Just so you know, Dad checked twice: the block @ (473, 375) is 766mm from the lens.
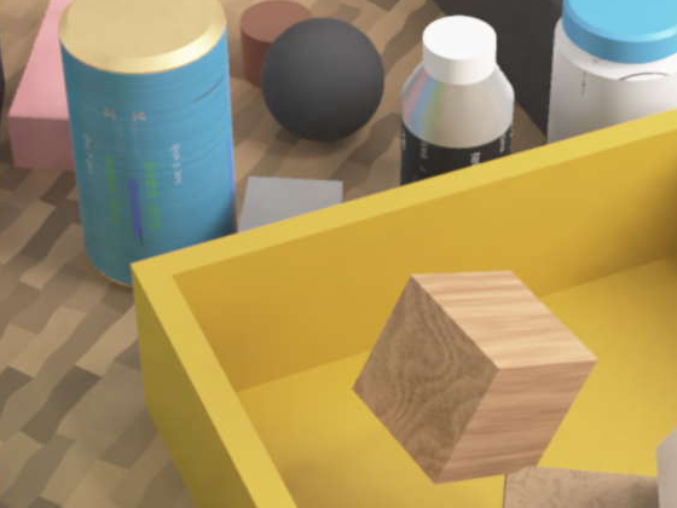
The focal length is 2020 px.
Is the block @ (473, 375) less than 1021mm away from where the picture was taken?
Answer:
yes
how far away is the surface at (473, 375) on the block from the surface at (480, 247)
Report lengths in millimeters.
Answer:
170
